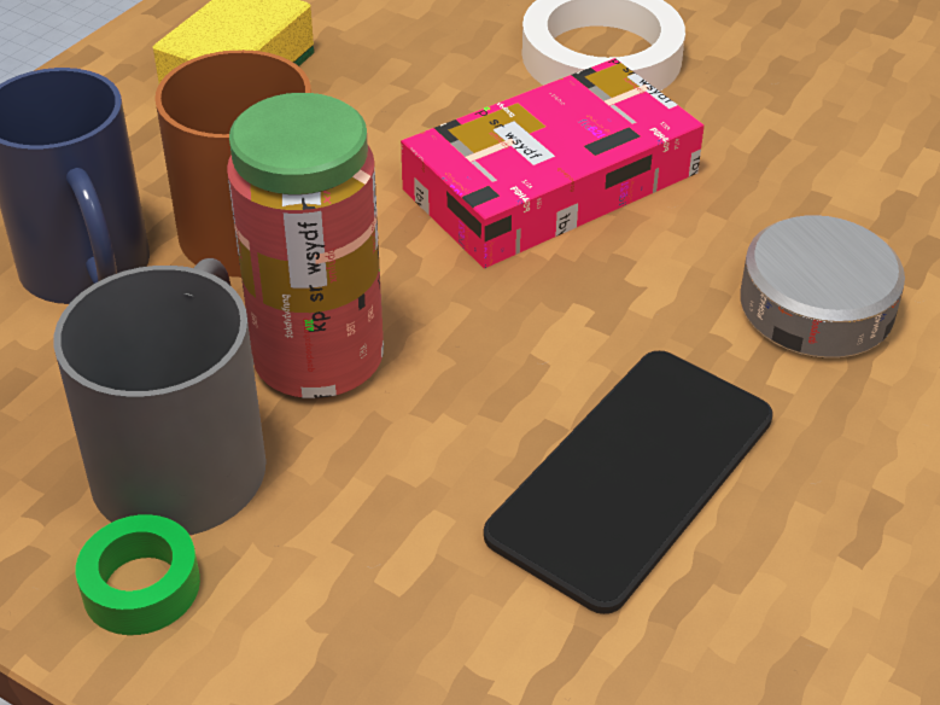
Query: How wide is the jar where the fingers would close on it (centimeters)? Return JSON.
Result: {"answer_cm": 6.5}
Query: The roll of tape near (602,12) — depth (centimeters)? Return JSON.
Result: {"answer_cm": 101.7}
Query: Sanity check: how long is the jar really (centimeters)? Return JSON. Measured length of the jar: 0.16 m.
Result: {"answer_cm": 16}
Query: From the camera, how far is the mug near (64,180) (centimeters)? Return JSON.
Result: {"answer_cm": 76.8}
